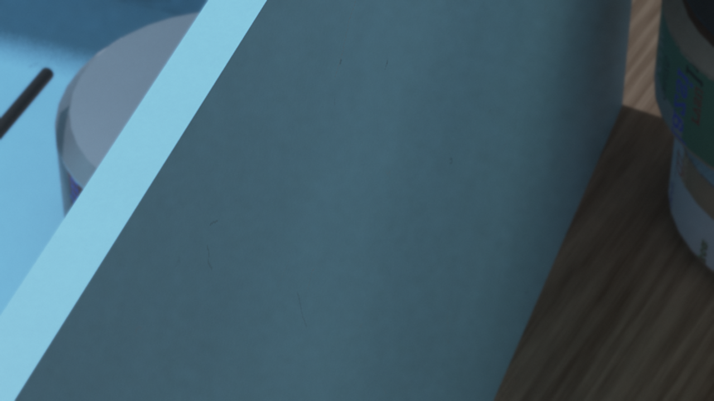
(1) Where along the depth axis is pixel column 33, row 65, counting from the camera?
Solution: 27.1 inches
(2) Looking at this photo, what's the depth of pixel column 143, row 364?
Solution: 13.5 inches
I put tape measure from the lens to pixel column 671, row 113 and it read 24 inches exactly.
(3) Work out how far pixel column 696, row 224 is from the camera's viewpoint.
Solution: 24.6 inches
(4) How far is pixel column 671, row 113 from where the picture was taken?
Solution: 24 inches
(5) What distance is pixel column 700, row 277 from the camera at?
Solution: 24.8 inches
